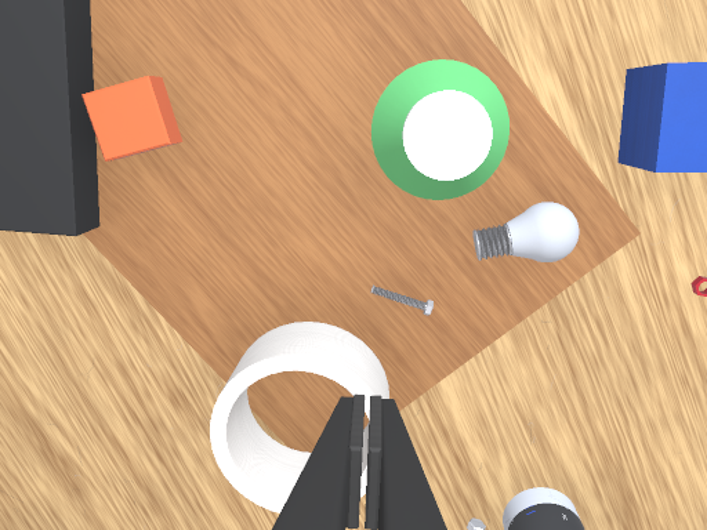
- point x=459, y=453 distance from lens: 36.2 cm
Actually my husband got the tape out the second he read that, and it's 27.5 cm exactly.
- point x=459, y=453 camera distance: 27.5 cm
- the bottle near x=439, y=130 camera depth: 15.6 cm
